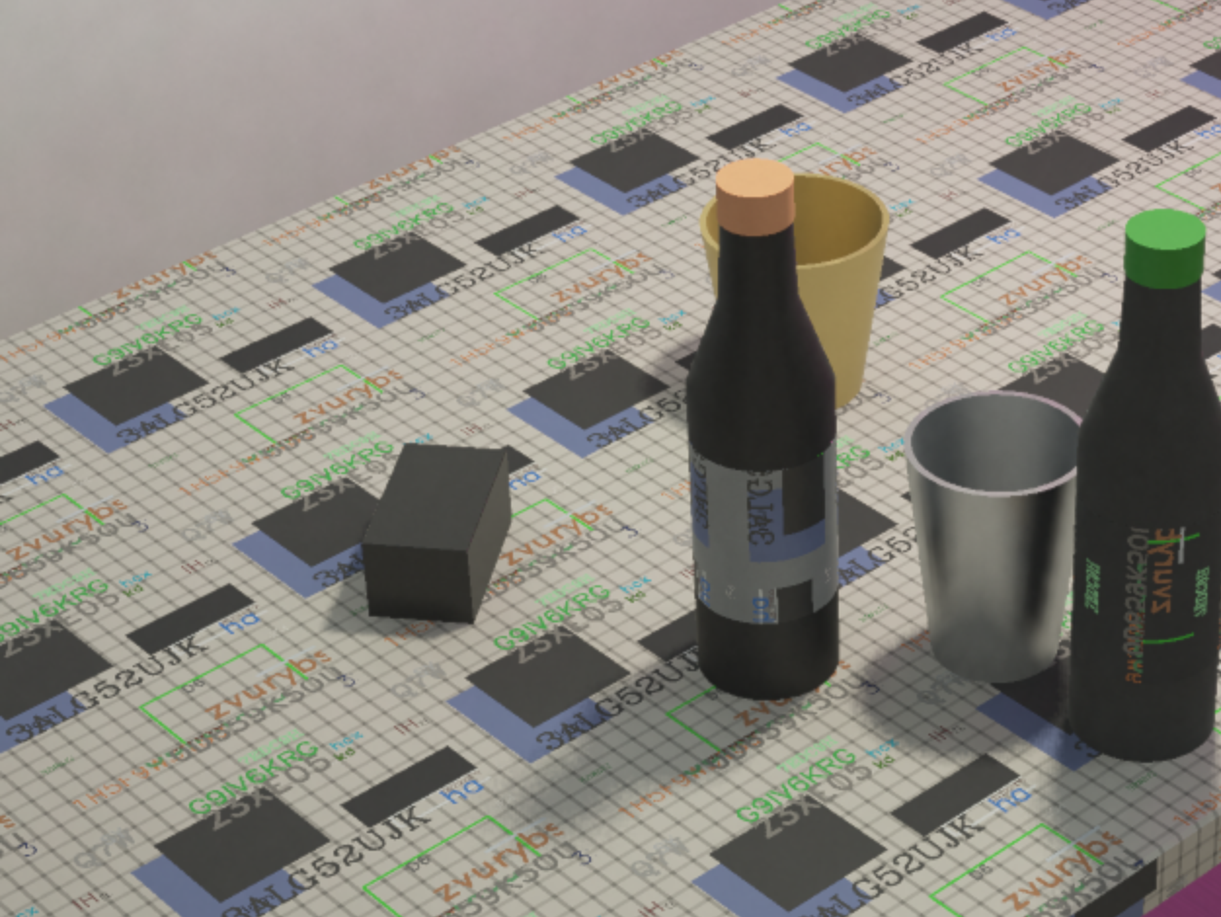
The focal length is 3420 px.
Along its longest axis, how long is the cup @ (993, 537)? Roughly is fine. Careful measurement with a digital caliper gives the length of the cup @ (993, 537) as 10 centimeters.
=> 10 centimeters
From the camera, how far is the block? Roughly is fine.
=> 121 centimeters
